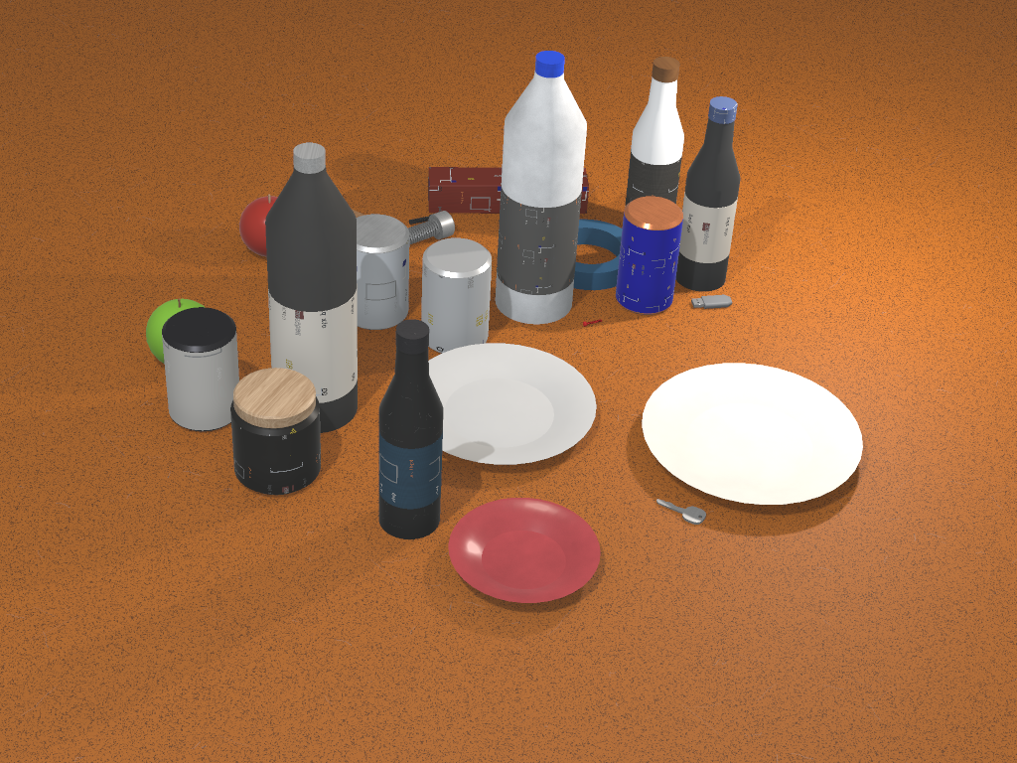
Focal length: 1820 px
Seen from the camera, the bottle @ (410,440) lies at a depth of 1.7 meters.
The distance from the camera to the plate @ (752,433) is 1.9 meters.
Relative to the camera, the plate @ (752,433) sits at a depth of 1.9 meters.
